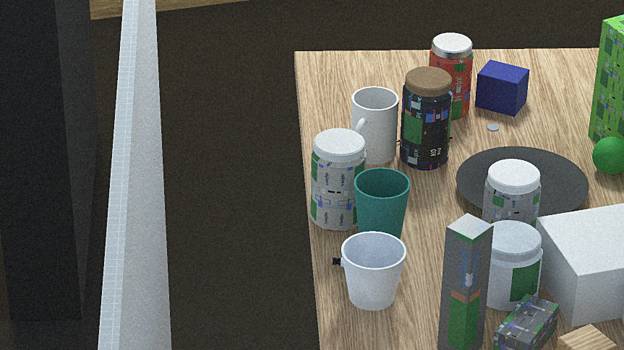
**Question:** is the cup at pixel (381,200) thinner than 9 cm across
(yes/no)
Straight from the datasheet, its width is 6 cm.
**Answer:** yes

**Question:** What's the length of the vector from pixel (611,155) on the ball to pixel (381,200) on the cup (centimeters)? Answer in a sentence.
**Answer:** I get 36 cm.

